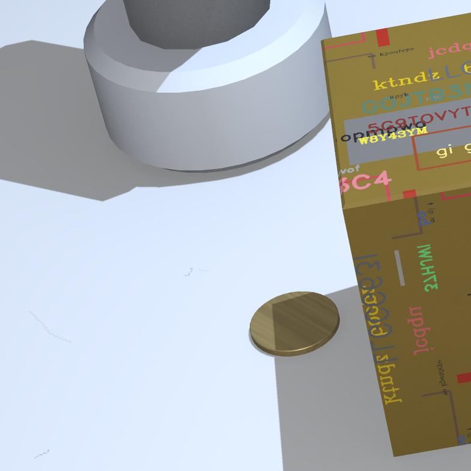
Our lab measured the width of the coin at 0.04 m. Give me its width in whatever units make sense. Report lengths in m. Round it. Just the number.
0.04

